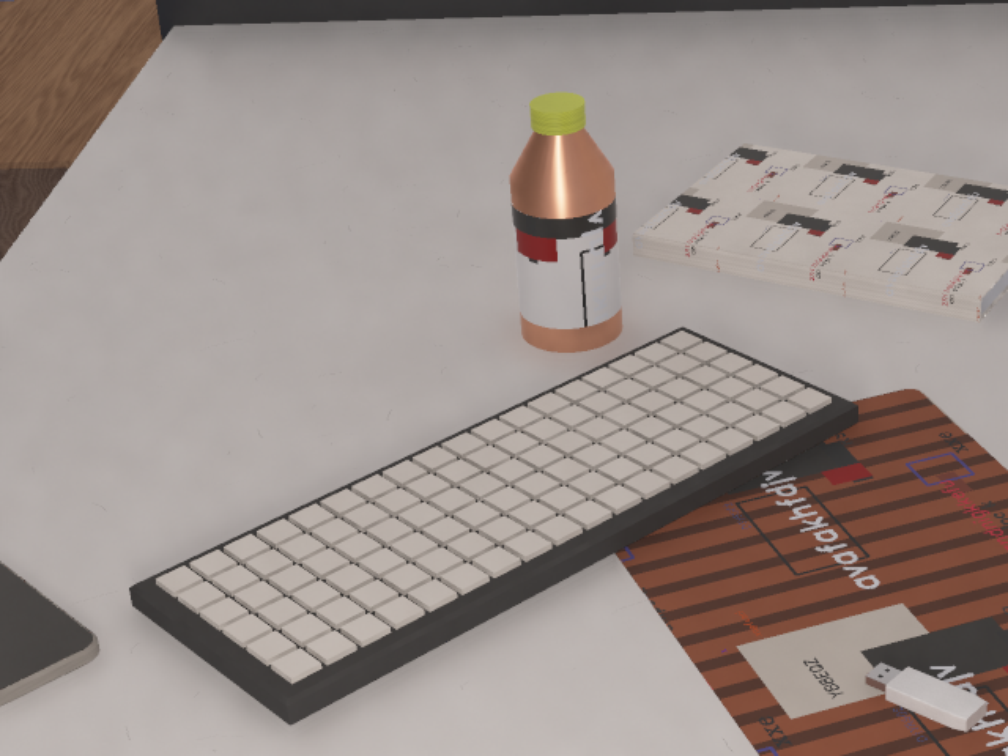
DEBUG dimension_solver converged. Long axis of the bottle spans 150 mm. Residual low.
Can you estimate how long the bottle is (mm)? 150
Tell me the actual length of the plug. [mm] 54
